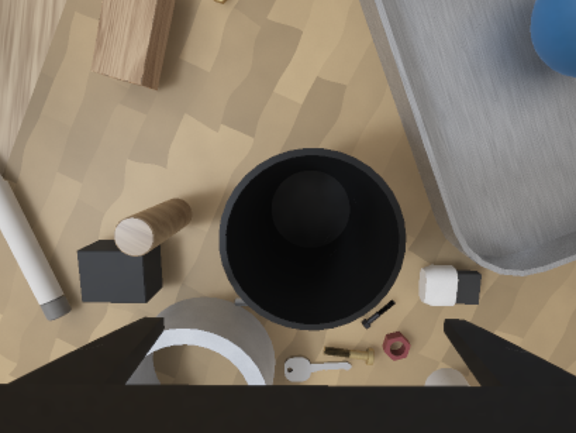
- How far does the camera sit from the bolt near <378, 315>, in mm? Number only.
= 272
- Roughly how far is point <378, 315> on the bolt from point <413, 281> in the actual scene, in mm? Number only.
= 33
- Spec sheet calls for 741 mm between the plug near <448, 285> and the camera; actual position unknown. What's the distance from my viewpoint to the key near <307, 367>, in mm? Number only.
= 283
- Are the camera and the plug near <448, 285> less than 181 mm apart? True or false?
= False
